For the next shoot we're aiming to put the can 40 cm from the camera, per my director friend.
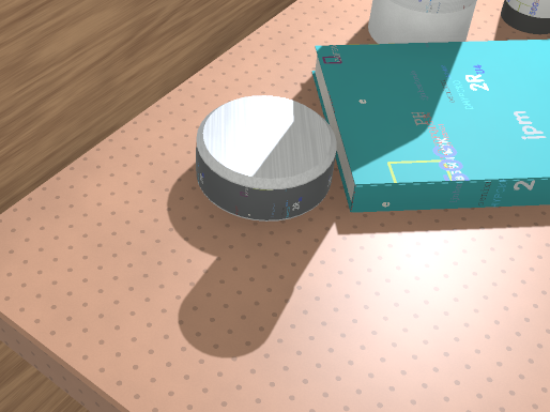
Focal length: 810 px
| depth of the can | 47 cm. |
